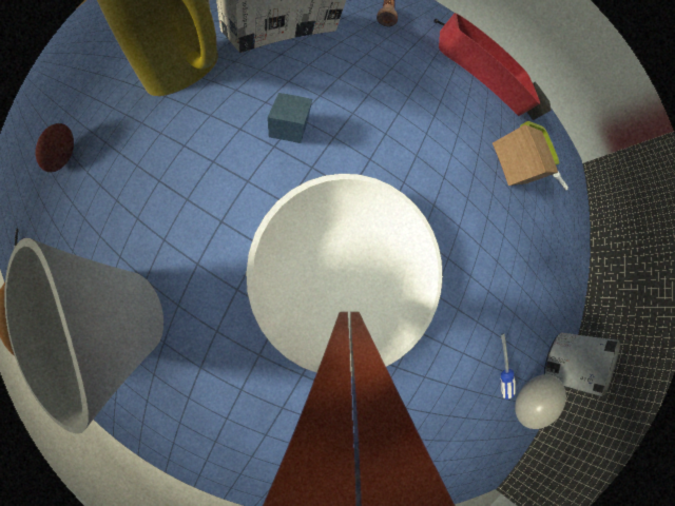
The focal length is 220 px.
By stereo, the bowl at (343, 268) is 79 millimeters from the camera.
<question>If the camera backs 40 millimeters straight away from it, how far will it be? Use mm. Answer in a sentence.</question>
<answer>Going by the figure you gave, it's 119 millimeters.</answer>
